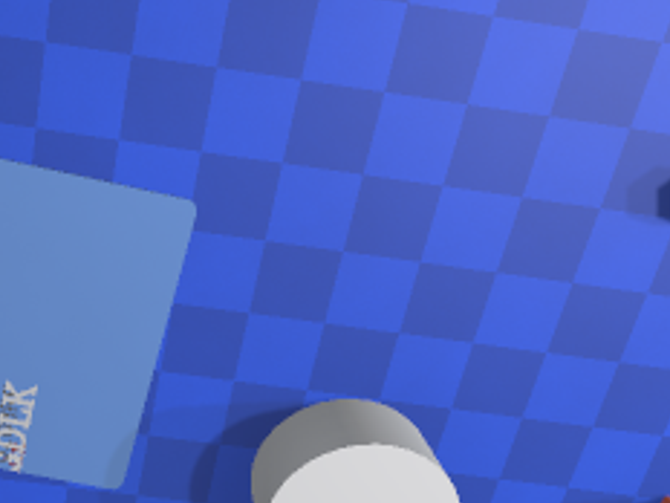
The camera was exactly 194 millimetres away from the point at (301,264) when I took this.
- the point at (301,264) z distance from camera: 194 millimetres
